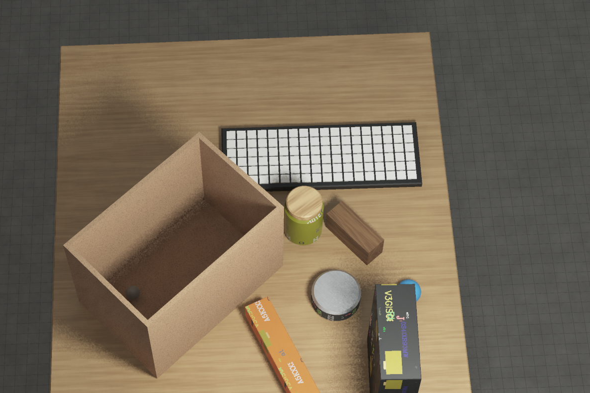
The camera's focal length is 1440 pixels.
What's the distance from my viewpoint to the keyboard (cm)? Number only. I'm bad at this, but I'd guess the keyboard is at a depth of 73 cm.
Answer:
262
